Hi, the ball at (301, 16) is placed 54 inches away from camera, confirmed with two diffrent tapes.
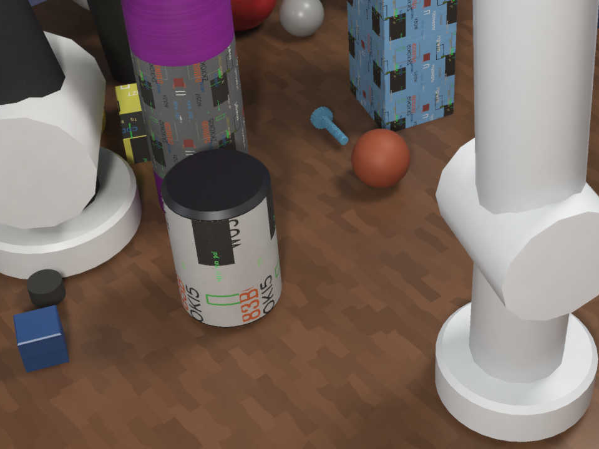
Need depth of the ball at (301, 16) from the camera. 54 inches.
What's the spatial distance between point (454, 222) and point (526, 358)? 5.2 inches.
